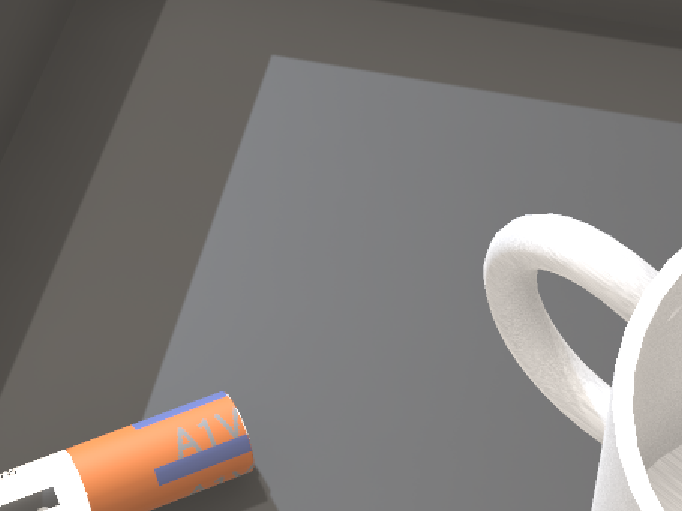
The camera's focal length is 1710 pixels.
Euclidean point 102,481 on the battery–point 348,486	2.5 inches
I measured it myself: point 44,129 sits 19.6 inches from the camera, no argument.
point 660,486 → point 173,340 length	5.9 inches
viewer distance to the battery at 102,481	15.7 inches
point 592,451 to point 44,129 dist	7.3 inches
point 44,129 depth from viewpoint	19.6 inches
